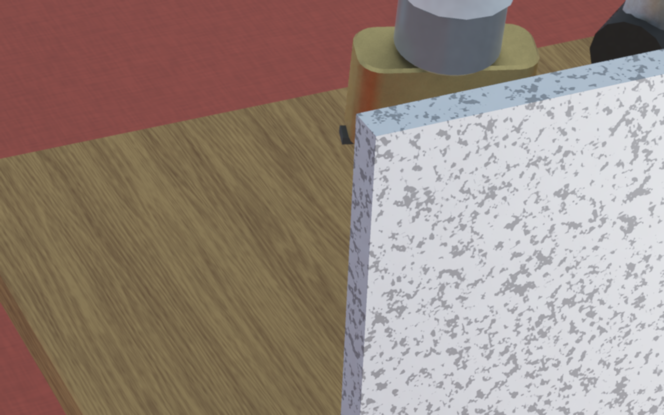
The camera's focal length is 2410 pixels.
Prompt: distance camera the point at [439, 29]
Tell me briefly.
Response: Somewhere near 1.4 meters.

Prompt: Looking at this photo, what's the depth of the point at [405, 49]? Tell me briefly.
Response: Maybe 1.4 meters.

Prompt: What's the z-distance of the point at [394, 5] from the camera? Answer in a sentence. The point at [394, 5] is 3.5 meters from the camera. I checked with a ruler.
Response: It's 3.5 meters away.

